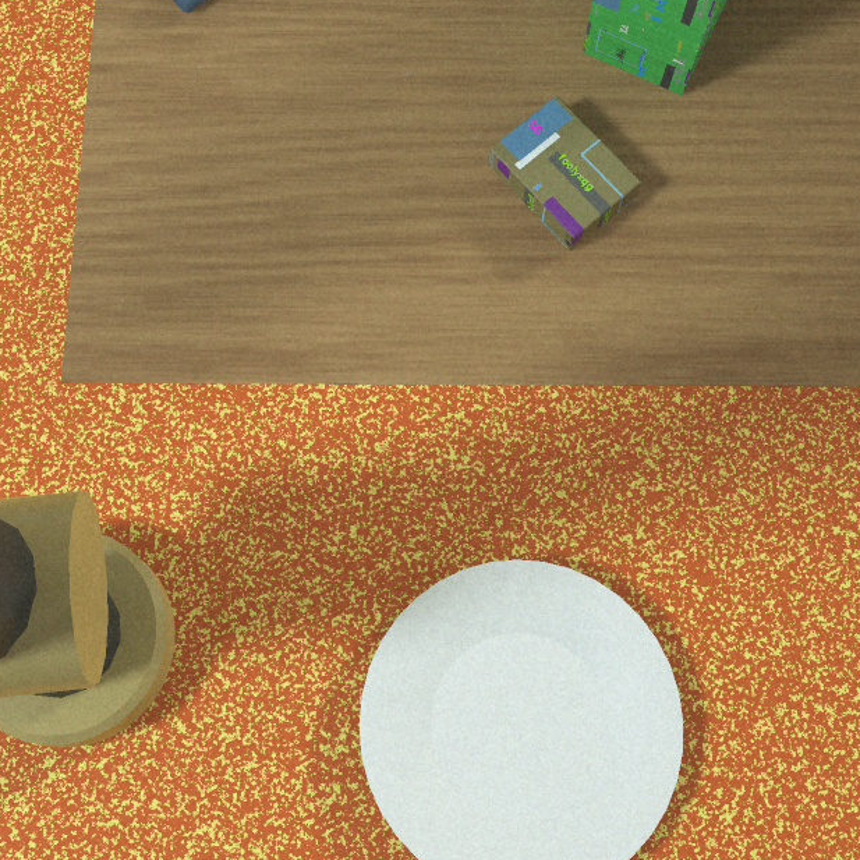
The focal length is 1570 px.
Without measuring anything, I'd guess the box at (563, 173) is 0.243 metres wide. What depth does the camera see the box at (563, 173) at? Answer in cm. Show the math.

Real size ≈ 6.8 cm
Edge pixels: (519, 125), (608, 219)
Size in the image = √((608 − 519)² + (219 − 125)²) = 129 px
Depth = focal length × real size / size in the image = 1570 × 6.8 / 129 = 82.8 cm
